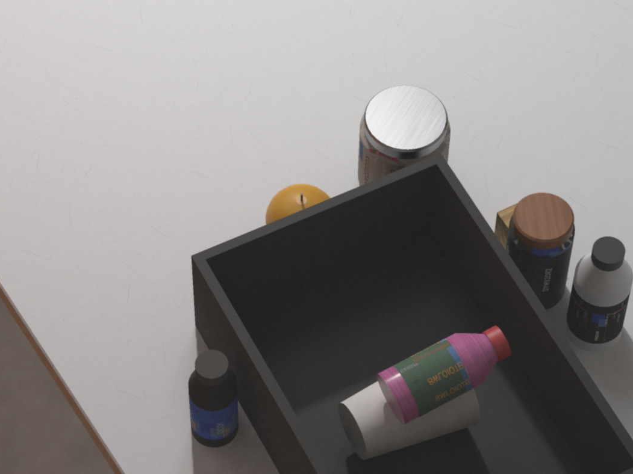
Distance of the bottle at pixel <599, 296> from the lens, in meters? 2.2m.
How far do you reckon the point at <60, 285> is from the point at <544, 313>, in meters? 0.5m.
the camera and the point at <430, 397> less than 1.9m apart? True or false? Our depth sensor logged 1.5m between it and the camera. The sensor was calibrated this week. True.
